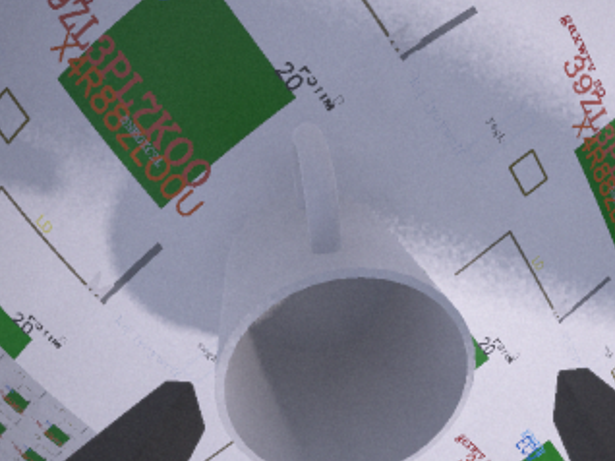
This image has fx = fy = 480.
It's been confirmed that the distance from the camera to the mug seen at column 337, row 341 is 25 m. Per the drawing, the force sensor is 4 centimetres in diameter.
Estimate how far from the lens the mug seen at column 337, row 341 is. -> 25 m can't be right. It looks like about 25 centimetres.
